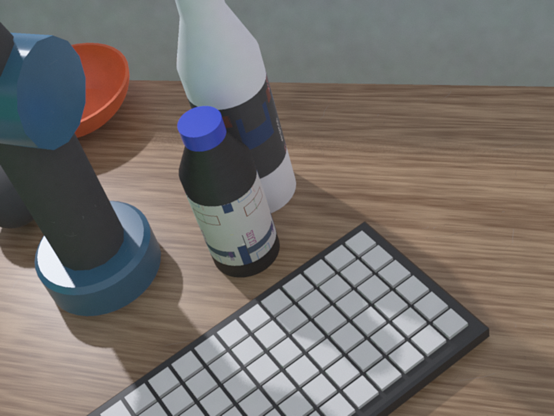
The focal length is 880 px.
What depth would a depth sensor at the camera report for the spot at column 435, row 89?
Around 0.759 m.

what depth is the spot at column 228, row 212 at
Around 0.611 m.

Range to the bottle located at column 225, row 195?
Around 0.599 m.

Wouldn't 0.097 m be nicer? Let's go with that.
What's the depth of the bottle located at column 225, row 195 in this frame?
Around 0.599 m.

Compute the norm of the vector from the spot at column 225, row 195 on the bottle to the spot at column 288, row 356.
Around 0.116 m.

